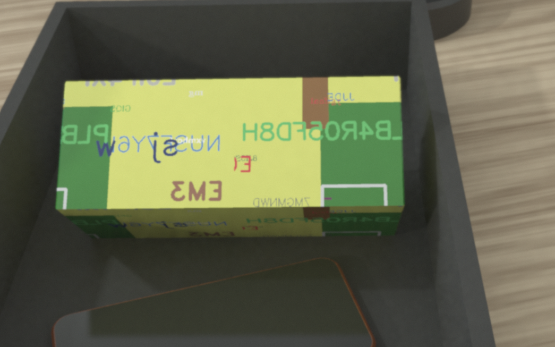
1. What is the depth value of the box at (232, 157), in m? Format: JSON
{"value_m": 0.472}
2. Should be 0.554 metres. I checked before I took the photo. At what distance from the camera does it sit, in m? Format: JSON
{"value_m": 0.554}
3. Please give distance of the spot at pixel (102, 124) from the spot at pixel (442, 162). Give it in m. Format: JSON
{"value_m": 0.216}
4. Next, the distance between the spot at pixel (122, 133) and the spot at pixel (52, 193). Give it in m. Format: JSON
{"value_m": 0.139}
